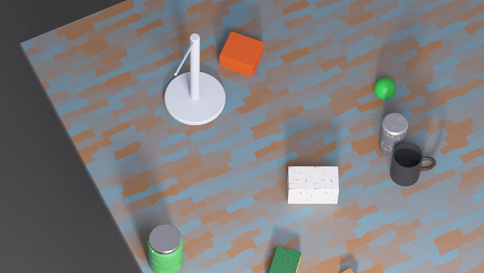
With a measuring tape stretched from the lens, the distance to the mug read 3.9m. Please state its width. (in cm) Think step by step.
Distance from the camera ≈ 390.0 cm (as stated)
Edge pixels: (392, 153), (419, 174)
Size in pixels = sqrt((419 - 392)^2 + (174 - 153)^2) = 34 px
Focal length ≈ 2050 px
Physical size = distance from the camera * size in pixels / focal length = 390.0 * 34 / 2050 = 6.5 cm
